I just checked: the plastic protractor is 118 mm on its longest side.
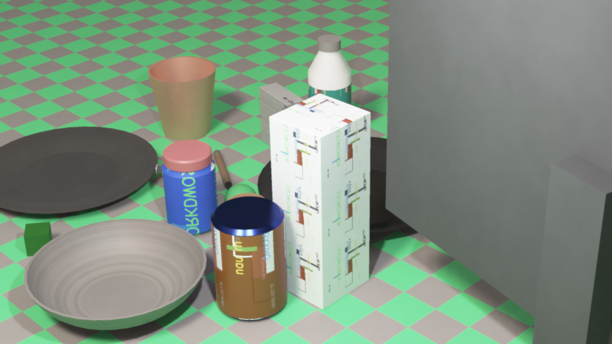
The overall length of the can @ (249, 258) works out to 126 mm.
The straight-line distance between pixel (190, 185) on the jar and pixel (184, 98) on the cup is 240 mm.
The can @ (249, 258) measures 72 mm across.
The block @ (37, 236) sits 1186 mm from the camera.
